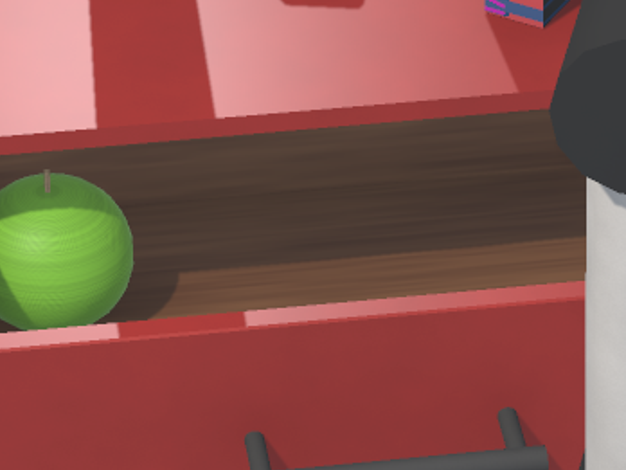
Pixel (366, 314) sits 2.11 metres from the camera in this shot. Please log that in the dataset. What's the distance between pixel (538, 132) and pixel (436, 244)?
~0.09 metres
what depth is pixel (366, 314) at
2.11 metres
